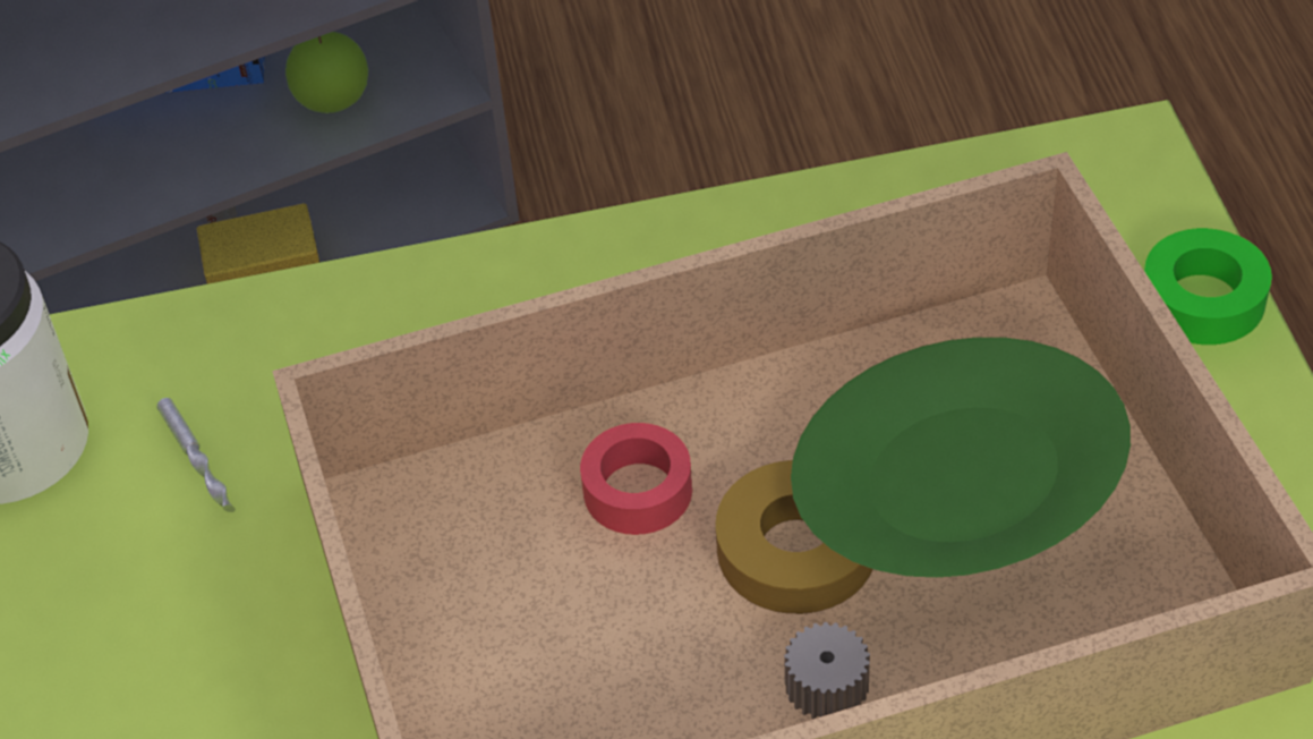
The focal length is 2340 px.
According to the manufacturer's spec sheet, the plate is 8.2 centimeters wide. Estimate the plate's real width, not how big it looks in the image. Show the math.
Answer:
True size = 8.2 cm (your figure)
So the width is 8.2 cm.
